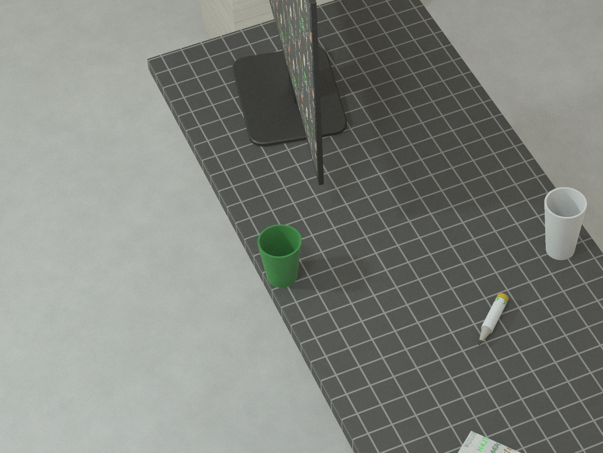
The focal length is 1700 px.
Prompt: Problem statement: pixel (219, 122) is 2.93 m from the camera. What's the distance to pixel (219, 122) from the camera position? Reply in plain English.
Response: The answer is 2.93 m.

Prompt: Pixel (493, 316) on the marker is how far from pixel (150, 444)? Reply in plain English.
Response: Straight line: 0.94 m.

